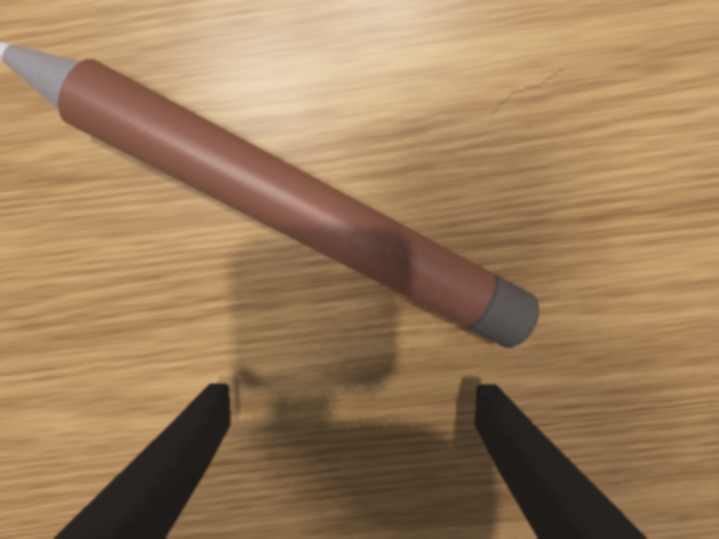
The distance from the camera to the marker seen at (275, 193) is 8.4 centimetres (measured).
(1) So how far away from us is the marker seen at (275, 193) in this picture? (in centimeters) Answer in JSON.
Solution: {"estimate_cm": 8.4}
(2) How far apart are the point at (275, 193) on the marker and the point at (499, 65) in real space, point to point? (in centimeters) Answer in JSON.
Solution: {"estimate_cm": 5.3}
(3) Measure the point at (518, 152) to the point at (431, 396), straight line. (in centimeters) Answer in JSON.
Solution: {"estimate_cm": 6.2}
